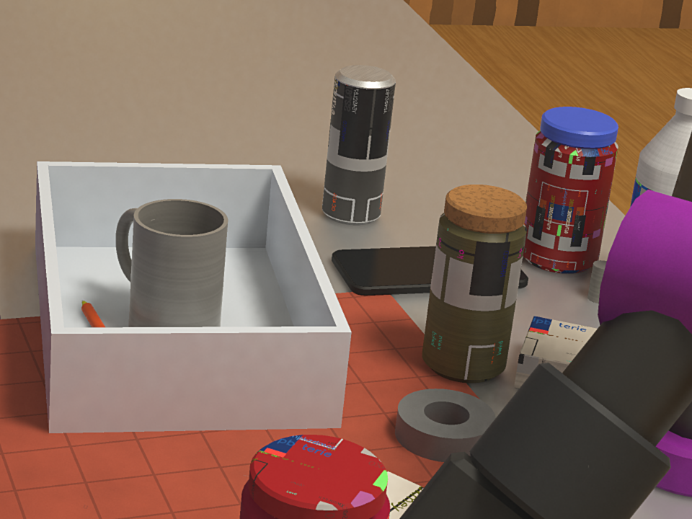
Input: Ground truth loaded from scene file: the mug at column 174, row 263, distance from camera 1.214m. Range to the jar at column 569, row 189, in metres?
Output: 1.404
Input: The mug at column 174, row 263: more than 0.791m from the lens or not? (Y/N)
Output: Y.
